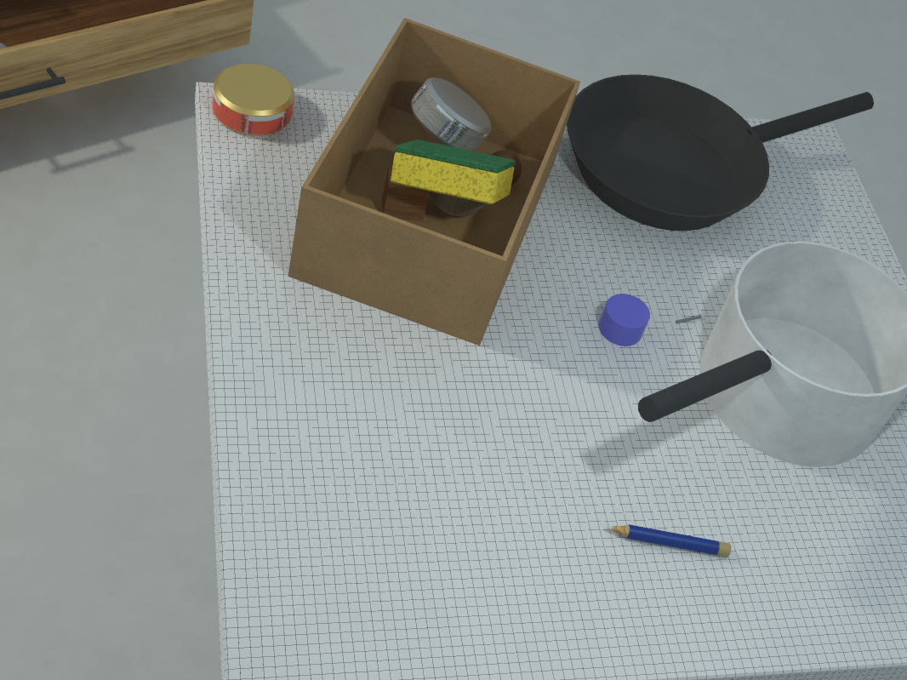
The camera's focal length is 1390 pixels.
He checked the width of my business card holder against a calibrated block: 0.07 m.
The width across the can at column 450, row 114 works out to 0.08 m.
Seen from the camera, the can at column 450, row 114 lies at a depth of 1.42 m.
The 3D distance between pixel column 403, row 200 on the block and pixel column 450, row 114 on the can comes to 0.1 m.
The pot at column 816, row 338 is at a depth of 1.48 m.
